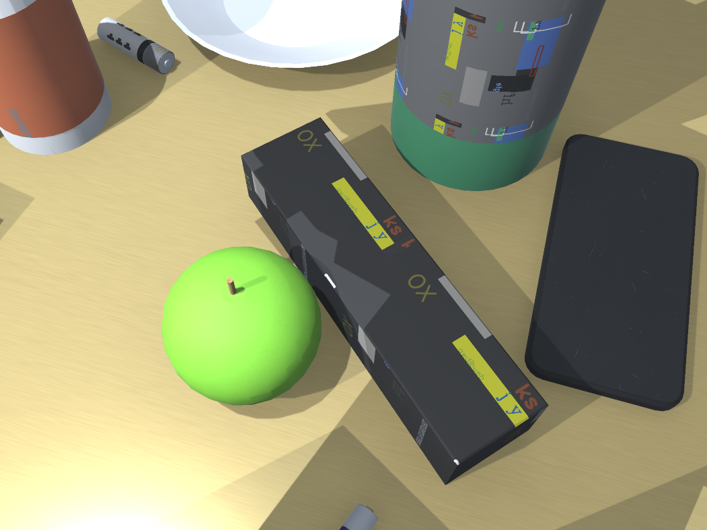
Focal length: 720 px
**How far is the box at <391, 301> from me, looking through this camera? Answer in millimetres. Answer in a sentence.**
The range from the camera to the box at <391, 301> is 311mm.

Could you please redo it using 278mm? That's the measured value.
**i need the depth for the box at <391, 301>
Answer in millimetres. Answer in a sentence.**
The box at <391, 301> has a depth from the camera of 278mm.

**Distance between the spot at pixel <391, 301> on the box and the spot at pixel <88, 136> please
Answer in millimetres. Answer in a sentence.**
A straight line from the spot at pixel <391, 301> on the box to the spot at pixel <88, 136> would be 182mm long.

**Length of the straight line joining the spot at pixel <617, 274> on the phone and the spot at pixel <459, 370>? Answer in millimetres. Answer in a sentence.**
From the spot at pixel <617, 274> on the phone to the spot at pixel <459, 370> it is 97mm.

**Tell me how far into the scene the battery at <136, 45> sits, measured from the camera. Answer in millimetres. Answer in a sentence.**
Relative to the camera, the battery at <136, 45> sits at a depth of 371mm.

